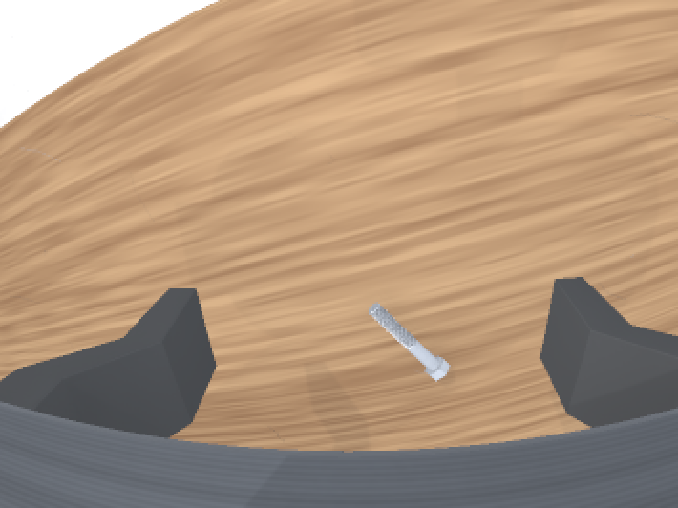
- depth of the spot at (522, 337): 0.123 meters
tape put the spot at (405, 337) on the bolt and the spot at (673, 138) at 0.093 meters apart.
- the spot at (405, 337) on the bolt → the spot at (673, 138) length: 0.093 meters
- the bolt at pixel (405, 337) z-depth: 0.122 meters
